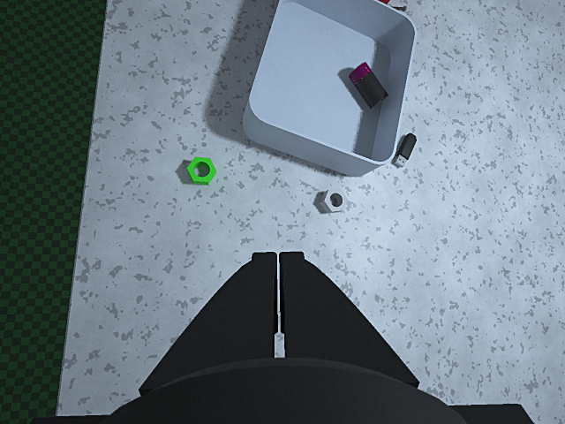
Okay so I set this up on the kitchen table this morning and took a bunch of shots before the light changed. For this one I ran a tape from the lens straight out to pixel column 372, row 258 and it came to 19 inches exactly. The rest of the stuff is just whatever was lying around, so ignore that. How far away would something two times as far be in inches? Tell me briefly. It works out to 38 inches.
